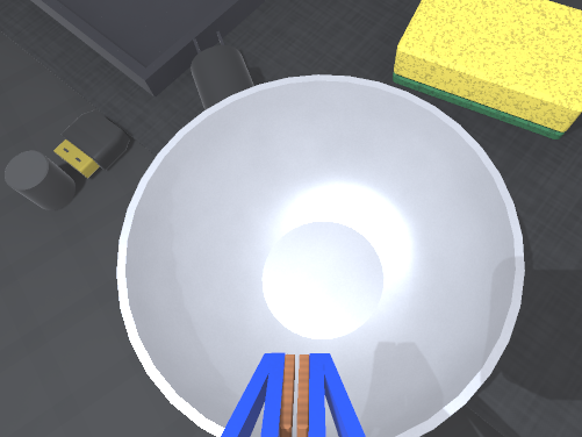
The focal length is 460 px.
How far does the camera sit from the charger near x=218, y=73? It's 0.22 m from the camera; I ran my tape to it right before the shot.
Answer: 0.22 m
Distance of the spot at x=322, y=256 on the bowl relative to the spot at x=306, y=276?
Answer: 0.012 m
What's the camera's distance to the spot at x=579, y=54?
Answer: 0.209 m
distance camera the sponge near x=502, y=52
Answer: 0.214 m
